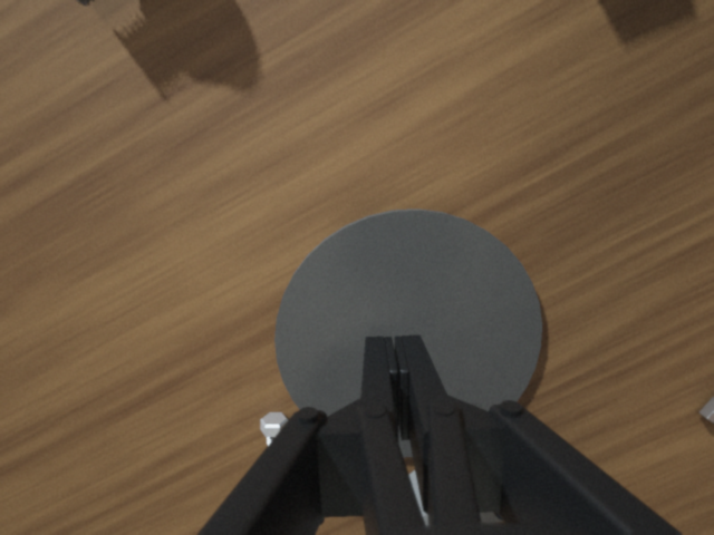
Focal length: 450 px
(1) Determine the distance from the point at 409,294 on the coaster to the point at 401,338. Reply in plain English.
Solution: Approximately 2.6 cm.
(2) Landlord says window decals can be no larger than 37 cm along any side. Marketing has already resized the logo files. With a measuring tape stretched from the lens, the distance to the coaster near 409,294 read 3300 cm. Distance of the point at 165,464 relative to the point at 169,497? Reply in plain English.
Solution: It's about 1.7 cm.
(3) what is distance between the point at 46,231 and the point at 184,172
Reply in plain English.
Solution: About 5.4 cm.
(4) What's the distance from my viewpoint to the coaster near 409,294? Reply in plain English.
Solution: I think there's been a mix-up: it looks like 16.5 cm, not 3300 cm.
